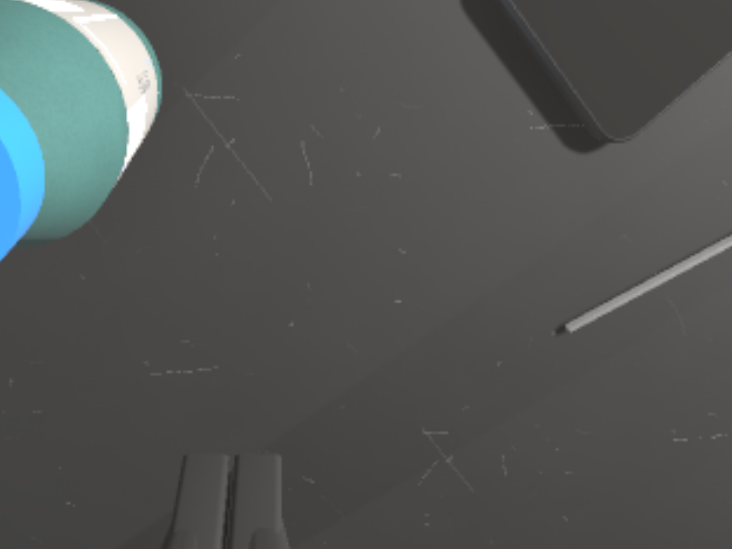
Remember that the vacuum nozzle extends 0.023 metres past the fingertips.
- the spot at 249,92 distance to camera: 0.207 metres
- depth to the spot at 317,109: 0.213 metres
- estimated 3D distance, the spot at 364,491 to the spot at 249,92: 0.172 metres
